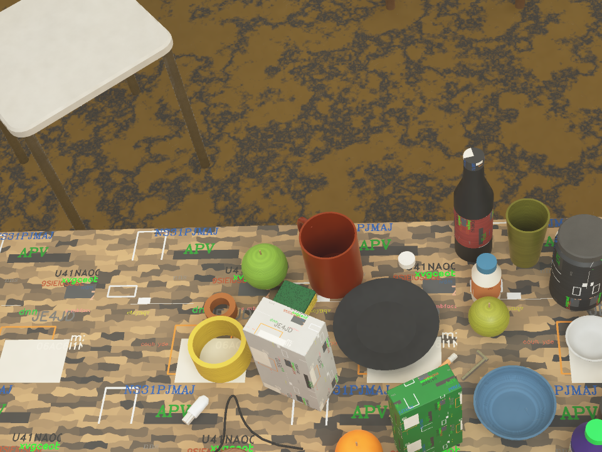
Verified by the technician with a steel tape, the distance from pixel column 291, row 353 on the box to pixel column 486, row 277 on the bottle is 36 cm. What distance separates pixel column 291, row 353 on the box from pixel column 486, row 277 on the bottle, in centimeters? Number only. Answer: 36
